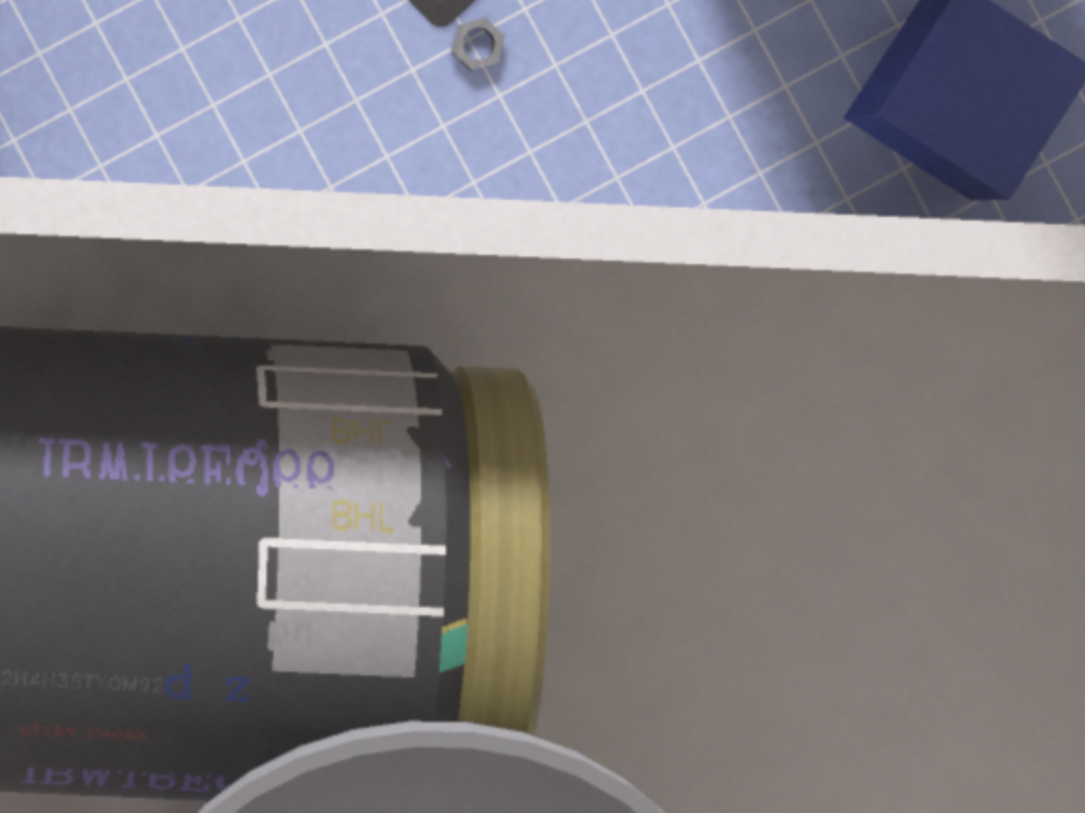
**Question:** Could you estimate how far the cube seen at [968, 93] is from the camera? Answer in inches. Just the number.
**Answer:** 33.3

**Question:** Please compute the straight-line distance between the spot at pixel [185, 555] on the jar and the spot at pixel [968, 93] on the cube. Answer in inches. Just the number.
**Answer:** 7.5

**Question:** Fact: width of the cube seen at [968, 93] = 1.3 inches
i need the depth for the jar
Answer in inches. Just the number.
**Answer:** 28.3

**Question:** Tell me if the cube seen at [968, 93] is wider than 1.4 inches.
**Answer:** No.

